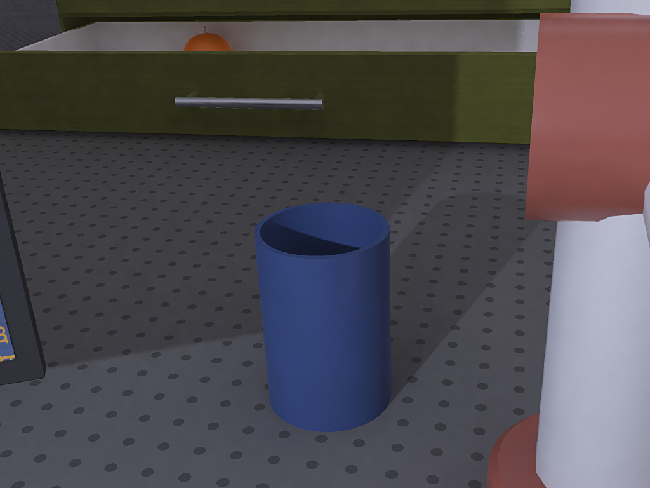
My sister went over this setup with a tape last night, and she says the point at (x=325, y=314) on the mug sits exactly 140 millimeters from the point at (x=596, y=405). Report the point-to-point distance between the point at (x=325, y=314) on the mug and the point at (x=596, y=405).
140 millimeters
